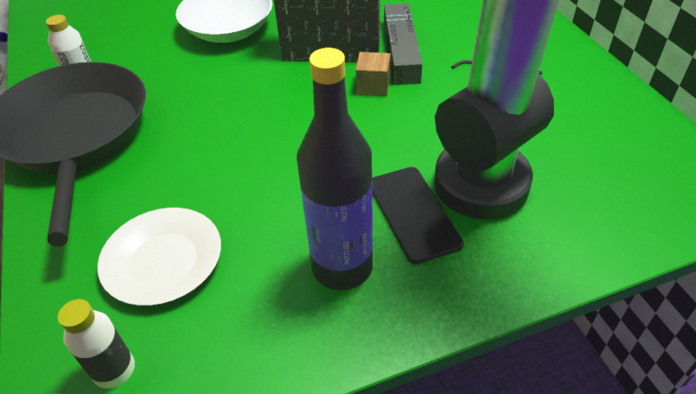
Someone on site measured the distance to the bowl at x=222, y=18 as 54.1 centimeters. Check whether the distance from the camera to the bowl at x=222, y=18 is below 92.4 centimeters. yes
